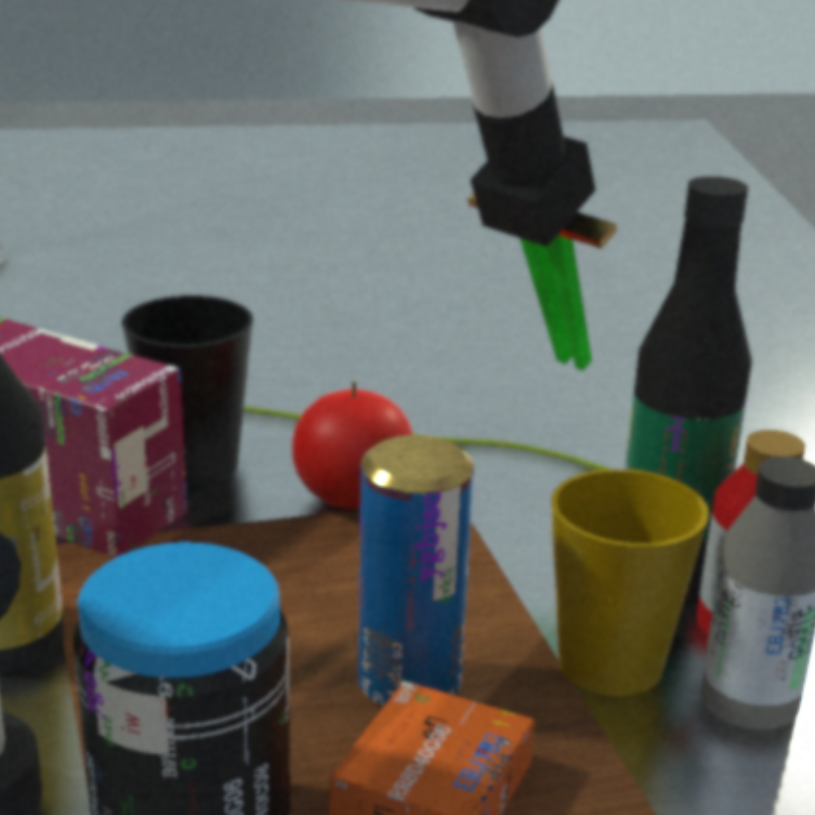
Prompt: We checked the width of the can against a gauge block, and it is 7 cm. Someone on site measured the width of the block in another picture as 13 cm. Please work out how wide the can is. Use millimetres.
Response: 70

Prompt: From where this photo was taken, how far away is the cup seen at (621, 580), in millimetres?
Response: 1031

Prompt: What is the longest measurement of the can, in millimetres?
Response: 169

